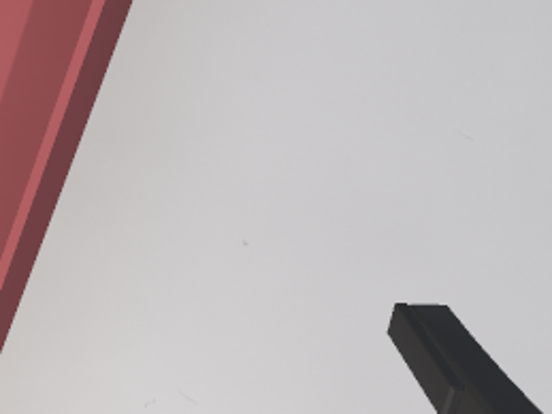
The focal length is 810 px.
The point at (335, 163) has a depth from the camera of 19.1 cm.
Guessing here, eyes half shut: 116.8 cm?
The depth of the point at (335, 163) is 19.1 cm.
